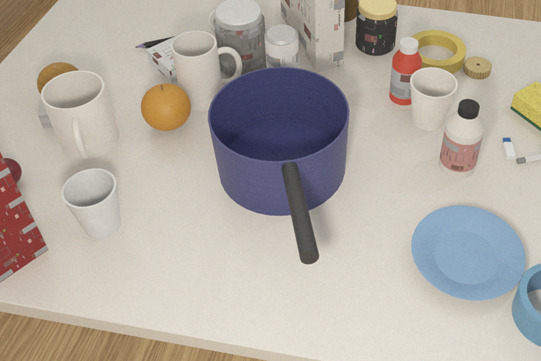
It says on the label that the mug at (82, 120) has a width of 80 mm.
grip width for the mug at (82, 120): 80 mm
